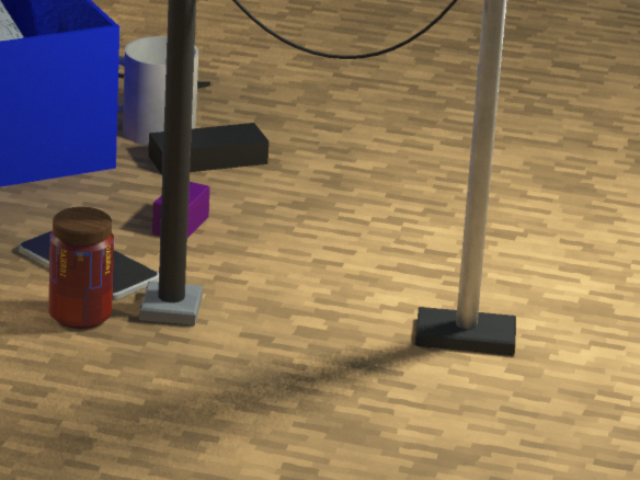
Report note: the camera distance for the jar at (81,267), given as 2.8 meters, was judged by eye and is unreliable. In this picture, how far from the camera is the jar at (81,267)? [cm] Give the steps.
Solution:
Real size ≈ 6.1 cm
Edges: (49, 267), (111, 268)
Size in the image = √((111 − 49)² + (268 − 267)²) = 62 px
Focal length ≈ 2620 px
Distance from the camera = focal length × real size ÷ size in the image = 2620 × 6.1 ÷ 62 = 257.8 cm
